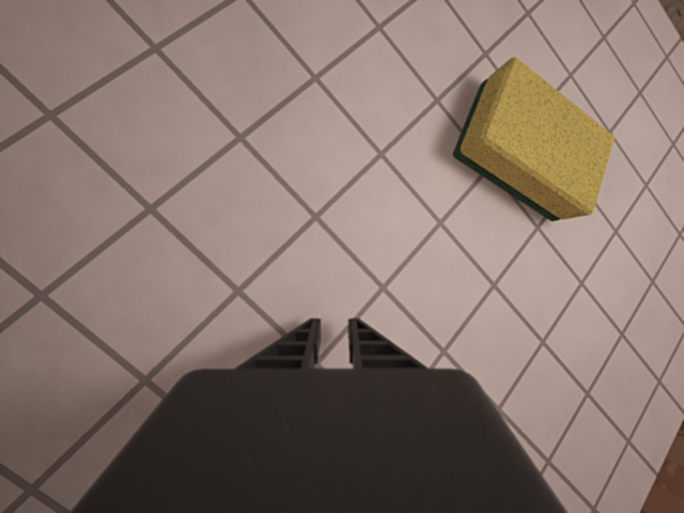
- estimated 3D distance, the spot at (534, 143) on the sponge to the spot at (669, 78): 8.2in
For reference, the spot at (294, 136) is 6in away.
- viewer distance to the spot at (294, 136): 6in
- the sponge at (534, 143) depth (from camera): 6.5in
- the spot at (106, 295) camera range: 4.9in
